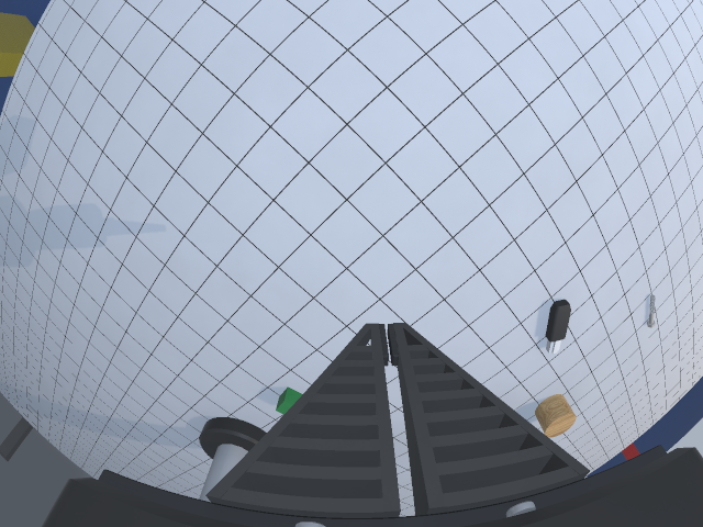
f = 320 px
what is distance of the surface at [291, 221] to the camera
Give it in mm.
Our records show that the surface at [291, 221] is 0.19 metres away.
The answer is 190 mm.
